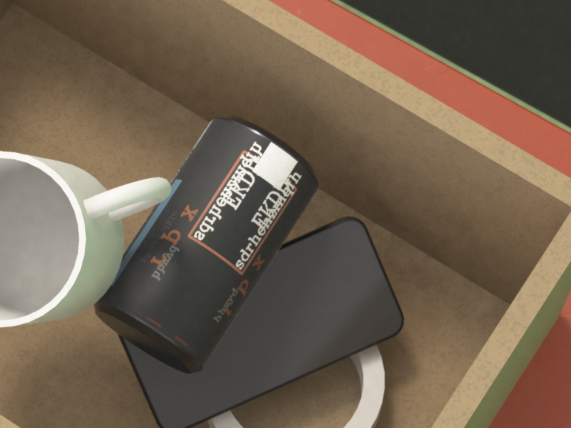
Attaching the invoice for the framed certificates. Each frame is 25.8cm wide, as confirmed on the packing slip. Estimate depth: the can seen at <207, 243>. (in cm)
103 cm.
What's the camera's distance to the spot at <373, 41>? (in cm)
121.1 cm.
